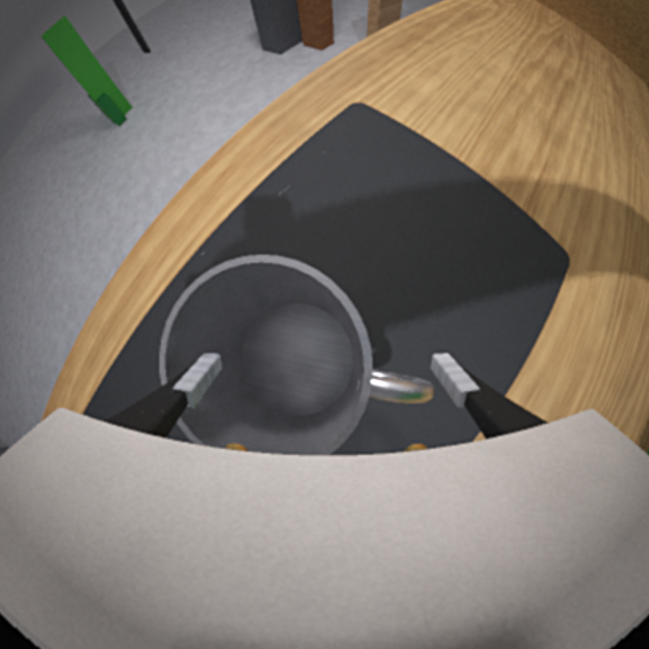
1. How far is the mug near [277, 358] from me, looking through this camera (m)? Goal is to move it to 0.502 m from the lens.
0.196
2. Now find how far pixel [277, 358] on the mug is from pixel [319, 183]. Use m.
0.141
